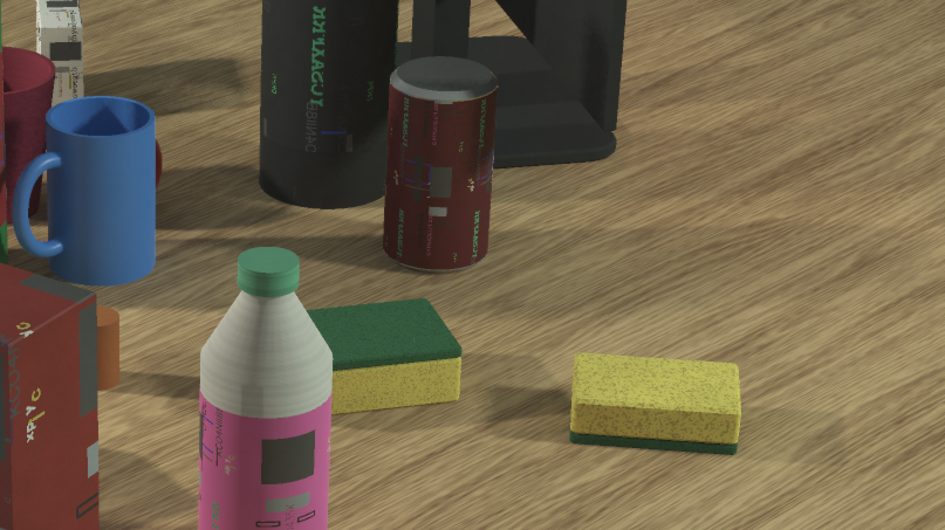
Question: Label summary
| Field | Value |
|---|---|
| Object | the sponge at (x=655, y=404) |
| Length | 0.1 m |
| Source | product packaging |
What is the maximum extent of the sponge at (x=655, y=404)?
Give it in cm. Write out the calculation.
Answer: True size: about 10.0 cm (given)
No estimate is needed, so the answer is 10.0 cm.
